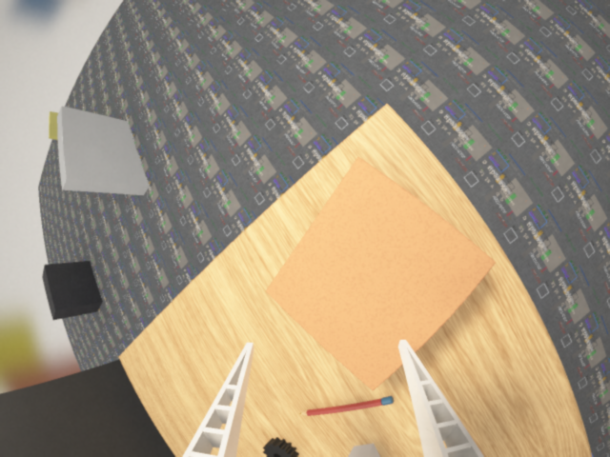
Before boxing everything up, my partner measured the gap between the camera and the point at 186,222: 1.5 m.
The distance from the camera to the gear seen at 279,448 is 0.24 m.
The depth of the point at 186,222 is 1.5 m.
